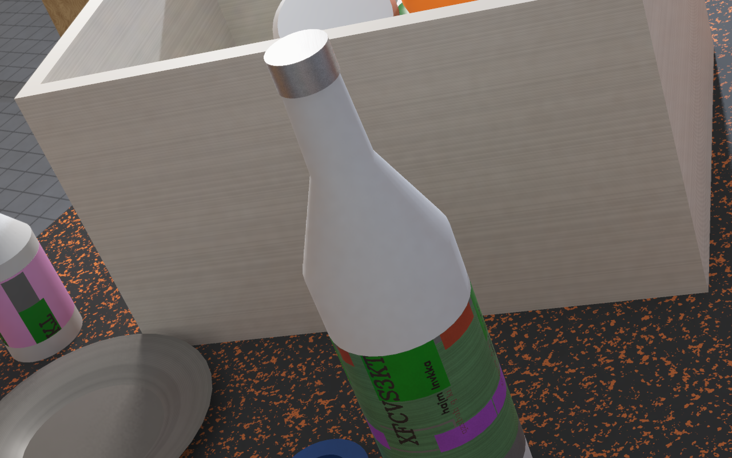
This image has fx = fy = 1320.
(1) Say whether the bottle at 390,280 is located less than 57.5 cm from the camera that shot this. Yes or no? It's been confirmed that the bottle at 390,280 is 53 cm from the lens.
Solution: yes
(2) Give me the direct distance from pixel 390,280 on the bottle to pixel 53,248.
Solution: about 51.1 cm
